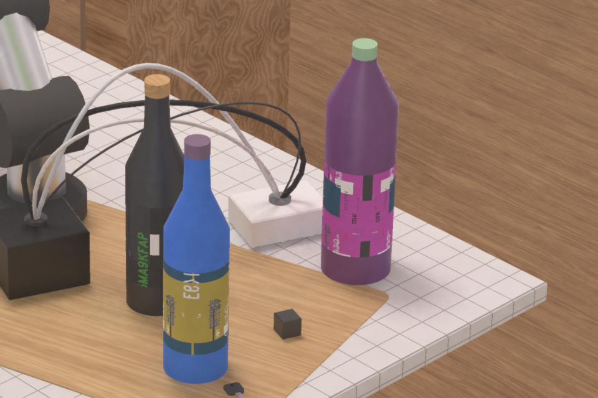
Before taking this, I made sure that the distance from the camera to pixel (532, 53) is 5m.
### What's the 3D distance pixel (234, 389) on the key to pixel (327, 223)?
Approx. 0.25m

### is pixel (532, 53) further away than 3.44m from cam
Yes

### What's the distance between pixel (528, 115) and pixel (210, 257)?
Approx. 2.22m

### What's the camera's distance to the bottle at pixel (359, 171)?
Approx. 2.8m

